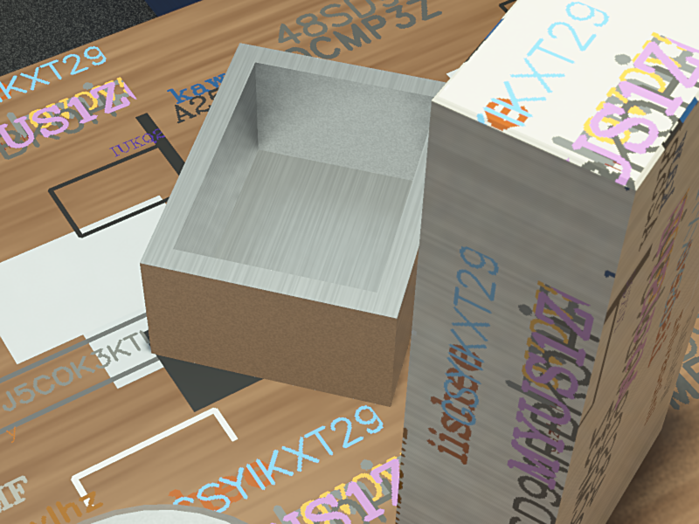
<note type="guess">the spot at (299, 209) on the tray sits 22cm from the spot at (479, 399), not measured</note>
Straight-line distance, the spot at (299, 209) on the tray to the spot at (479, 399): 17cm.
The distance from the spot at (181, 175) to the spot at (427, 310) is 15cm.
